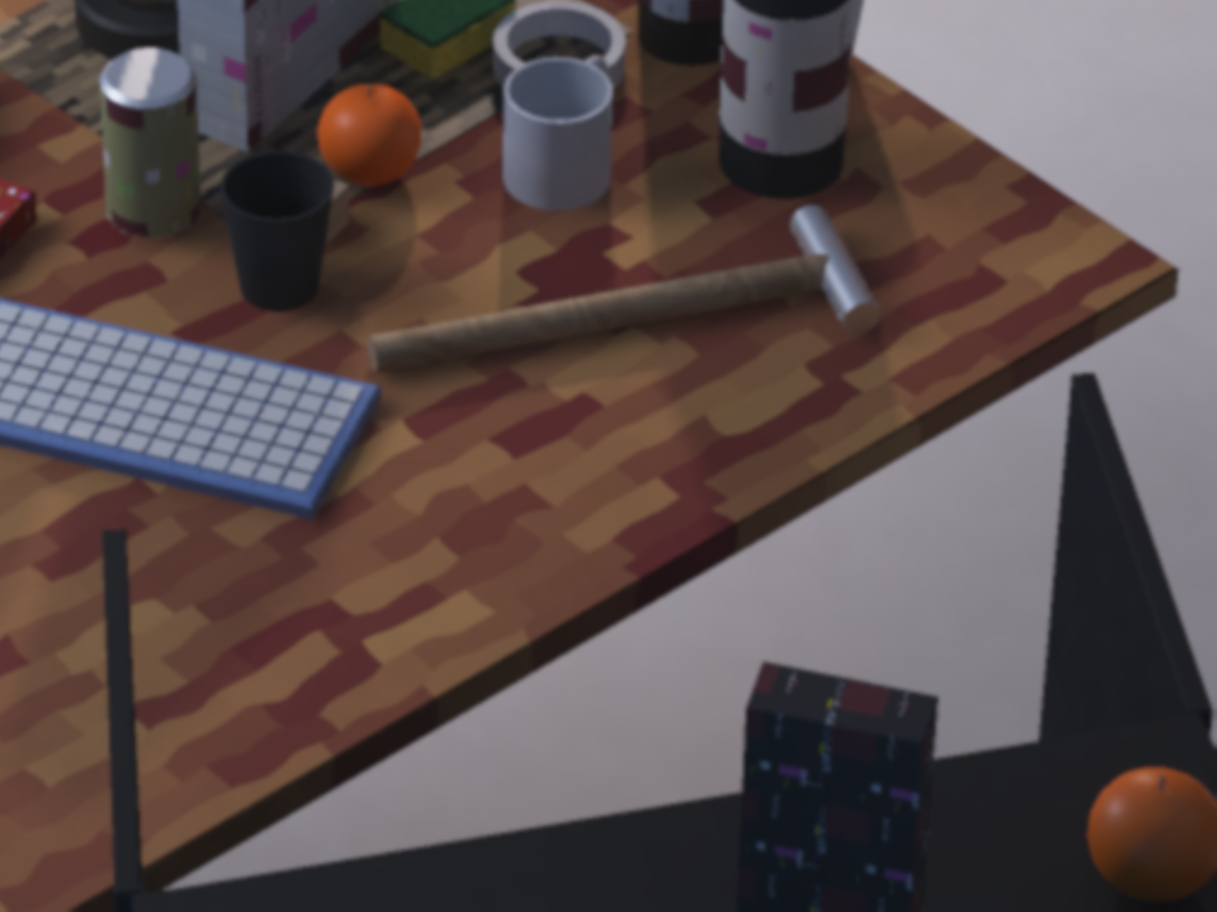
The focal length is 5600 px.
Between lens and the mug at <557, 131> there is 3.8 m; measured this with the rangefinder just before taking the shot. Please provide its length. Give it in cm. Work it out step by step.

Depth = 380.0 cm (your figure)
Endpoints: (557, 59), (557, 209)
Span in pixels = 209 - 59 = 150 px
Real span = depth * span in pixels / focal length = 380.0 * 150 / 5600 = 10.2 cm
